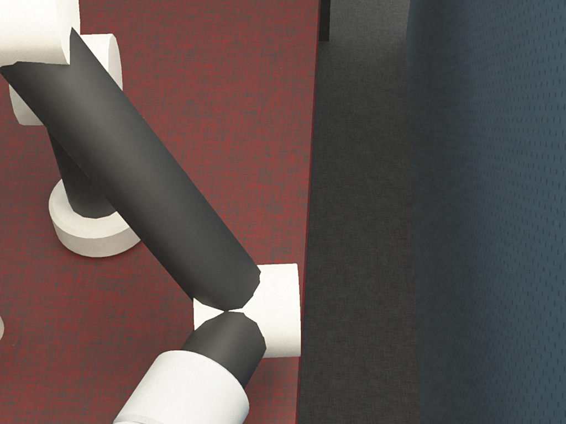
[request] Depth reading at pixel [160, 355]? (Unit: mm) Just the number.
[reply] 597
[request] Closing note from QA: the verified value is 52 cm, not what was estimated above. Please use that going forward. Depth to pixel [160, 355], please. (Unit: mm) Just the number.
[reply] 520
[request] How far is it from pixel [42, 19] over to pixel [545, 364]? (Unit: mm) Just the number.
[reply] 392
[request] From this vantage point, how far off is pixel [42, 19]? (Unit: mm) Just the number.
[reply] 436
